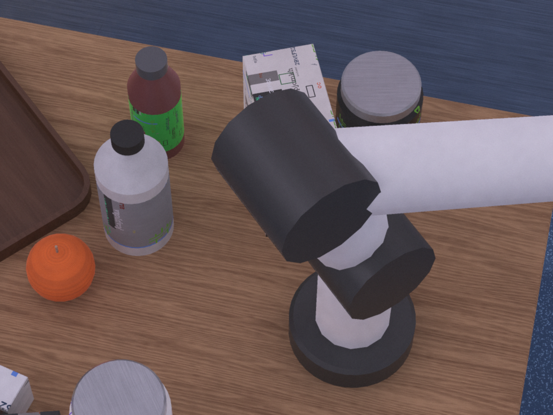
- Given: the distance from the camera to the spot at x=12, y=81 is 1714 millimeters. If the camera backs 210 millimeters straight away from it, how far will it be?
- 1924 millimeters
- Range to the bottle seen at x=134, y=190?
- 1529 millimeters
